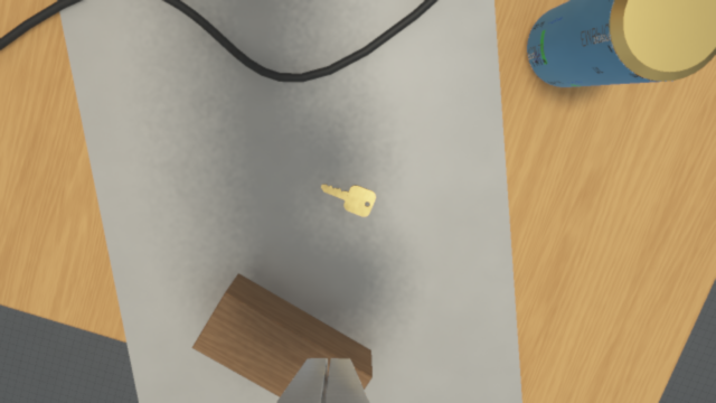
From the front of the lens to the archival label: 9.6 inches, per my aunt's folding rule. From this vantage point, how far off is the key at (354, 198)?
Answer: 15.4 inches
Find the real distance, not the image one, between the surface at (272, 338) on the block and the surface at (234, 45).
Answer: 7.7 inches
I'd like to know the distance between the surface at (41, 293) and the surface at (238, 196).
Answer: 6.4 inches
